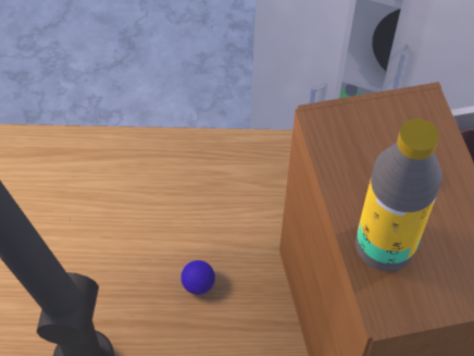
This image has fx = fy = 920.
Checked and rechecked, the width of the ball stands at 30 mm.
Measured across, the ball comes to 30 mm.
